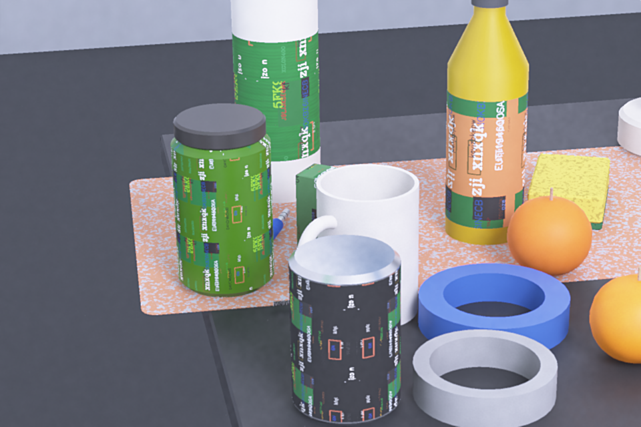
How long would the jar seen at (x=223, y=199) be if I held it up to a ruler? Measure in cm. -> 15.2
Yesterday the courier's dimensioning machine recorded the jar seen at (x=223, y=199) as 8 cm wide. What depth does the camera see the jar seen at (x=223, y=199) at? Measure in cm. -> 123.8
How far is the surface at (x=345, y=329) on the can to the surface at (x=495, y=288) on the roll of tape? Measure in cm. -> 24.6
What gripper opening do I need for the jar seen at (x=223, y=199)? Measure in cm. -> 8
